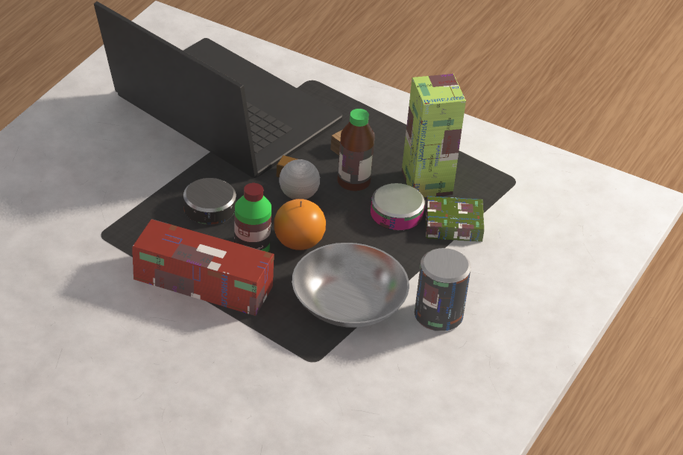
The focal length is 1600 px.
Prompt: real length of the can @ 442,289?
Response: 0.13 m

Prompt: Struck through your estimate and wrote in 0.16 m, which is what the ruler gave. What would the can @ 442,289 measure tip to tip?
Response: 0.16 m

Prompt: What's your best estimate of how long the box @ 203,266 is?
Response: 0.28 m

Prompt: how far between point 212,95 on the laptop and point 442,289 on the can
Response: 0.66 m

